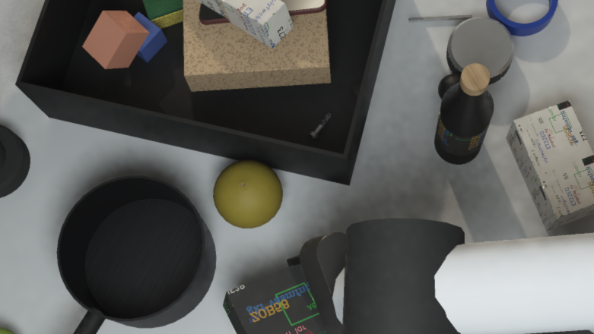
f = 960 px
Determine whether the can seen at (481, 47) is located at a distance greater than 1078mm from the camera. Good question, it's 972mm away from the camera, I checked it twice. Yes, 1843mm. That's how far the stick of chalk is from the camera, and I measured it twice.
no
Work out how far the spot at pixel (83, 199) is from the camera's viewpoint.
911mm
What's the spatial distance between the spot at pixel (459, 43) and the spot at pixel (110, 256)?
411mm
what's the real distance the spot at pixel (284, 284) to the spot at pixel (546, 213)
265mm
